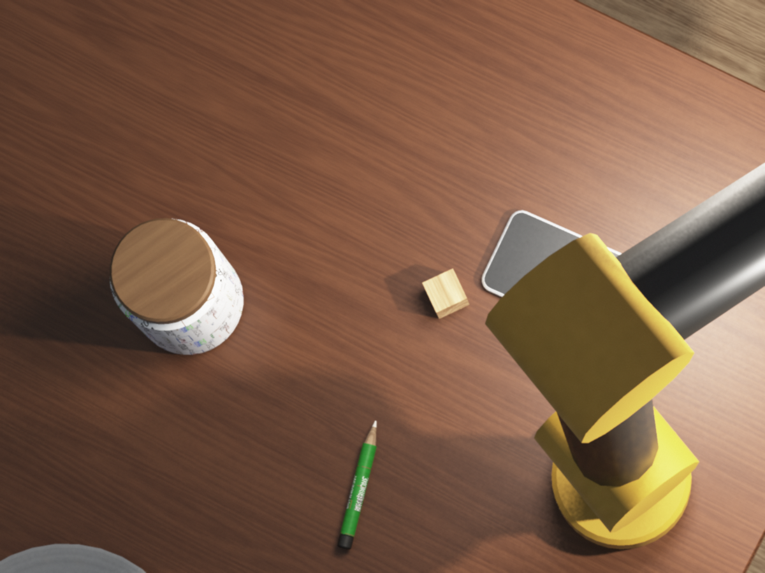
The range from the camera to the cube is 2.4 m.
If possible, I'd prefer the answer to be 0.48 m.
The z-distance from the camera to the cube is 2.4 m.
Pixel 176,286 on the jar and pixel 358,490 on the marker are 0.23 m apart.
